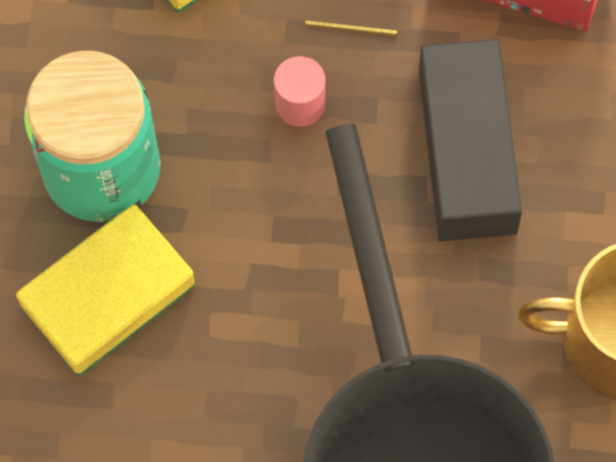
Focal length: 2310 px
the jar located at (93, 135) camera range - 5 feet.
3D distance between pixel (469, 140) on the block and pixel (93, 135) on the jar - 1 foot.
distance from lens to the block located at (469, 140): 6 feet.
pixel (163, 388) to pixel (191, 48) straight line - 1 foot.
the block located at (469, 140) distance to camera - 6 feet.
